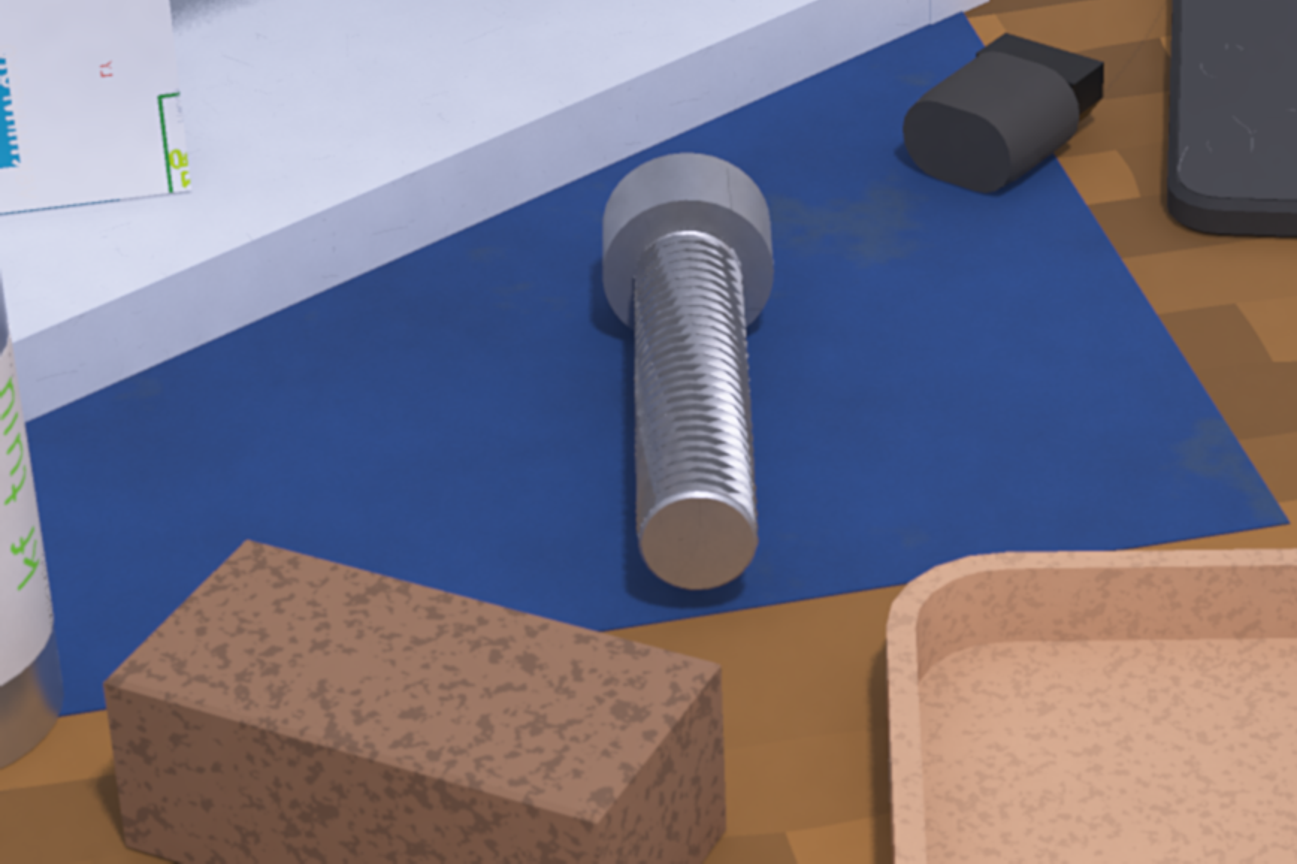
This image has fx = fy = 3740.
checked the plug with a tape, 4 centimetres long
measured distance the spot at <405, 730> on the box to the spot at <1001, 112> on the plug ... 23.6 centimetres
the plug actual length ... 4 centimetres
